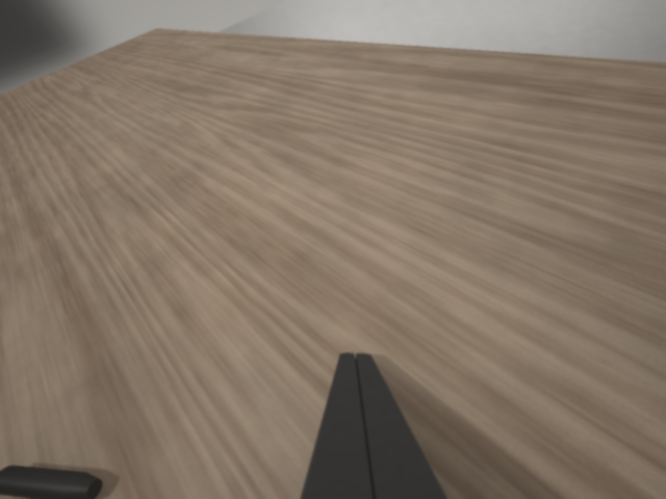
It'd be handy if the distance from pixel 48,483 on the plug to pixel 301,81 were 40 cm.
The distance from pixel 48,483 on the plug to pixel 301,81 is 34 cm.
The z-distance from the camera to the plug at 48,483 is 11 cm.
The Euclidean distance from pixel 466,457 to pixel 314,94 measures 30 cm.
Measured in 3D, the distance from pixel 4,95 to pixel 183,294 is 79 cm.
